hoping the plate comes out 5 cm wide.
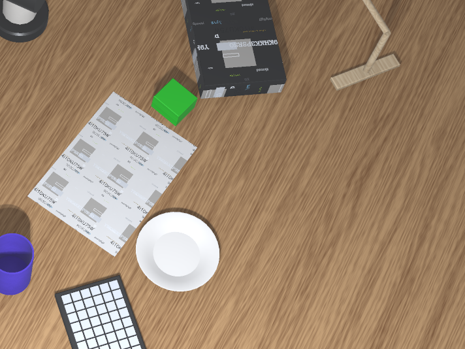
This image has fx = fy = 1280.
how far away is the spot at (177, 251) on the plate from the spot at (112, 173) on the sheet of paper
~21 cm.

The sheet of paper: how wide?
~21 cm.

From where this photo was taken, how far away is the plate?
~249 cm.

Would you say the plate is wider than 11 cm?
Yes.

